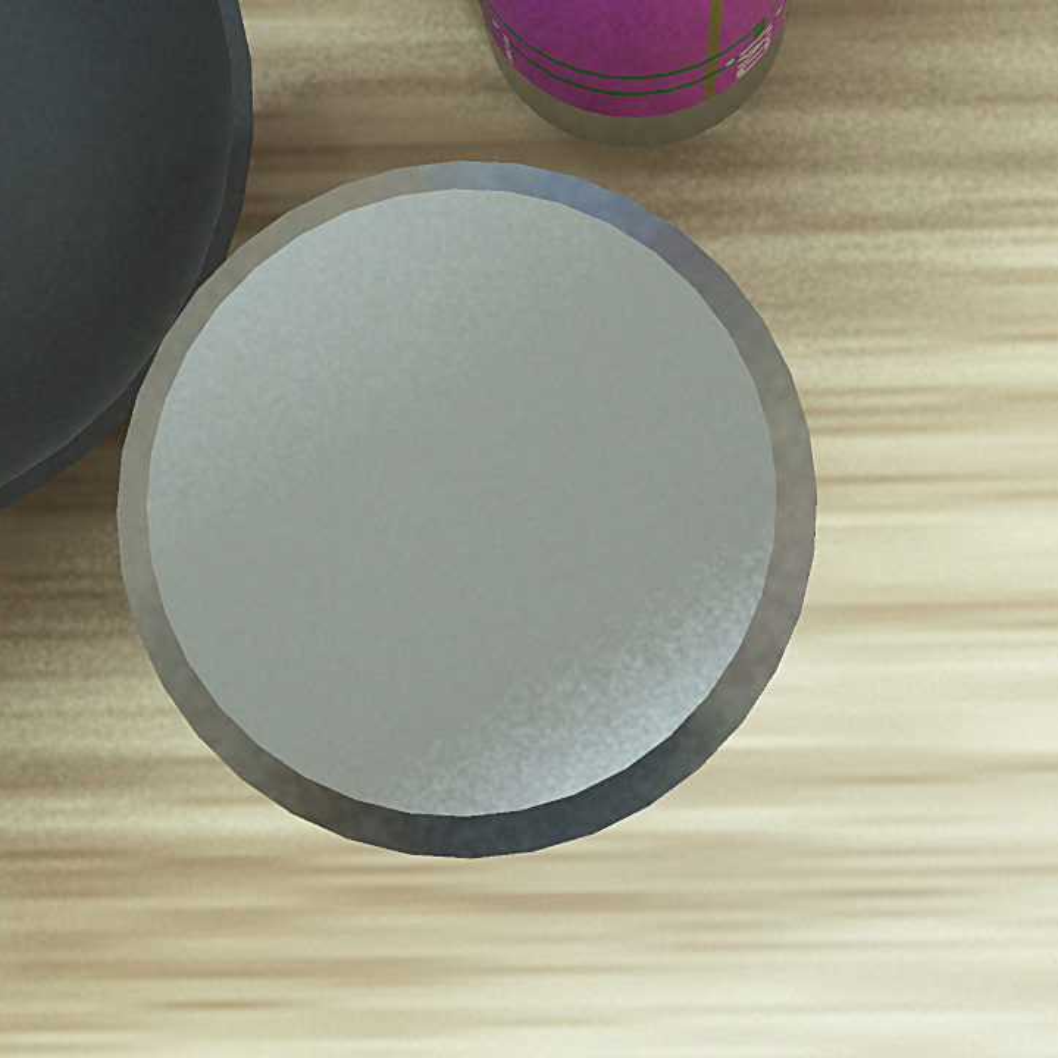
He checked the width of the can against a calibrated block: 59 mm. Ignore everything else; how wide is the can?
From what you told me, 59 mm.

